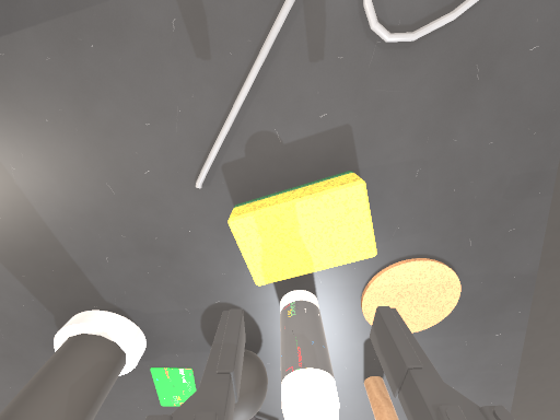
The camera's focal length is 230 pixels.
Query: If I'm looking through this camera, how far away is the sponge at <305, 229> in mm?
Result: 179mm
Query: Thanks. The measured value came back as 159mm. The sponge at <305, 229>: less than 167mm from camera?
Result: yes
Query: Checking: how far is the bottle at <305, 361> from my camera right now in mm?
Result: 155mm
